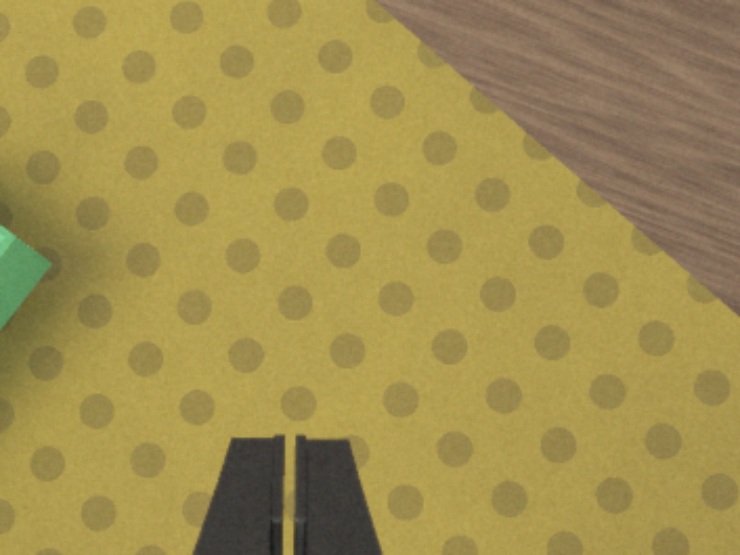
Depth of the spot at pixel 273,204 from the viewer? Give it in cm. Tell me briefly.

Looks like 24.9 centimeters.

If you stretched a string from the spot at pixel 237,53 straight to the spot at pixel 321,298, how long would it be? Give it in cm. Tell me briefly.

Approximately 5.7 centimeters.

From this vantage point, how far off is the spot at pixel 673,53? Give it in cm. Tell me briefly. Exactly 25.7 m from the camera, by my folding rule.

That 25.7 m doesn't fit this picture. I'd estimate 25.7 centimeters.

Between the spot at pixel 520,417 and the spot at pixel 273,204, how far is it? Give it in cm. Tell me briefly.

approx 6.9 centimeters

